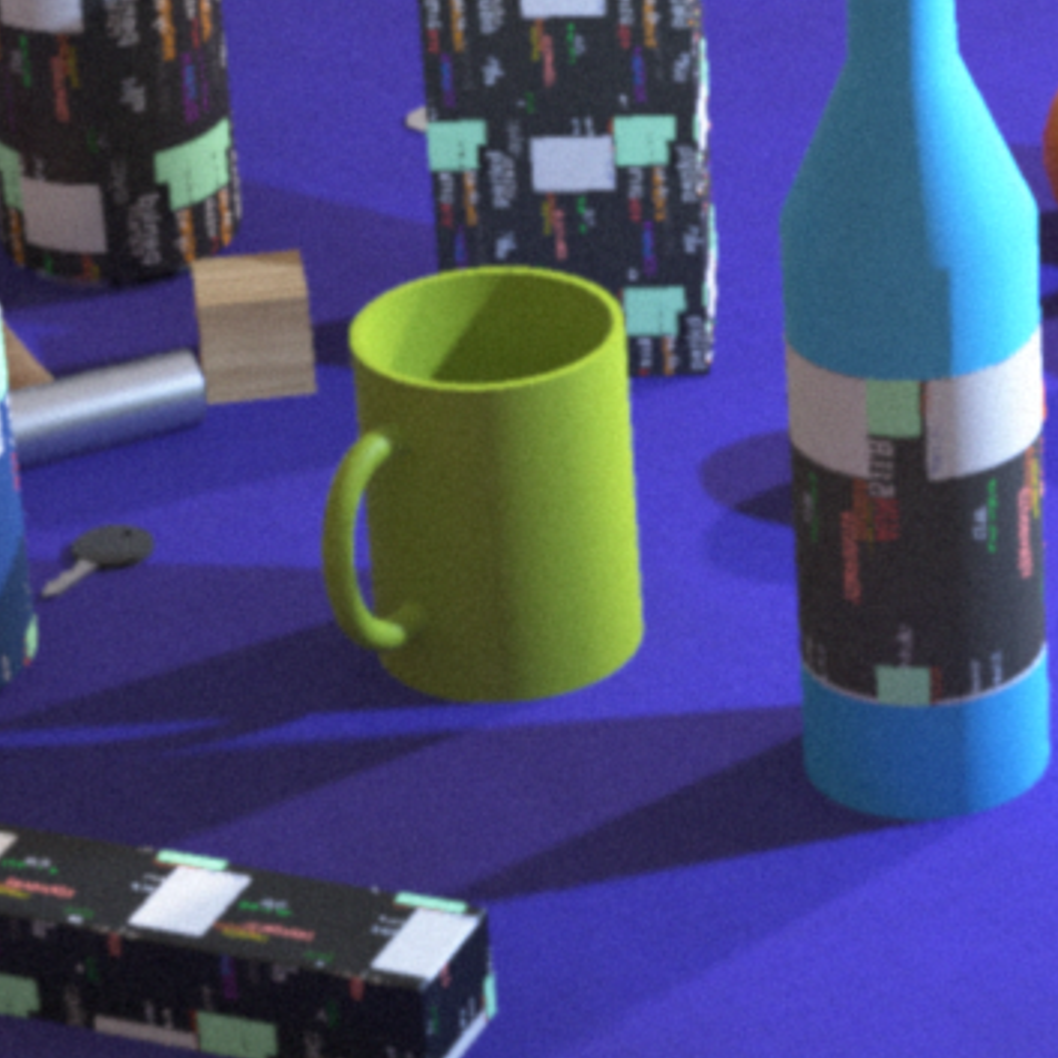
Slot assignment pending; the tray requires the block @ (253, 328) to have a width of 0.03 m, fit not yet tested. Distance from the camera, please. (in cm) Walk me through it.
True size: about 3.7 cm
Endpoints: (198, 332), (305, 321)
Size in pixels = sqrt((305 - 198)^2 + (332 - 321)^2) = 108 px
Focal length: about 5820 px
Depth = focal length * true size / size in pixels = 5820 * 3.7 / 108 = 199.4 cm
